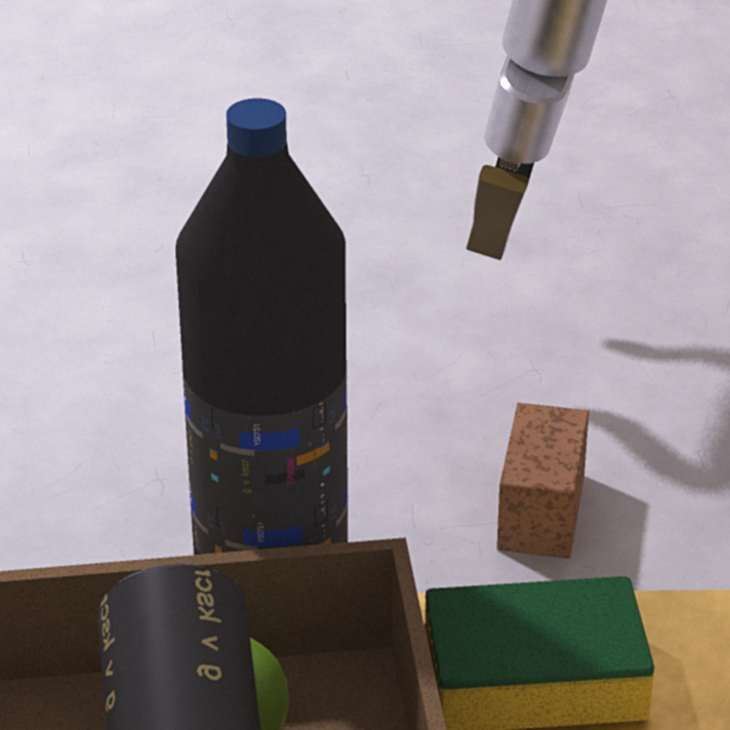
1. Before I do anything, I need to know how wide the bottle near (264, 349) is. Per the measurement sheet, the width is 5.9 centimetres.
No need to estimate: it's 5.9 centimetres.
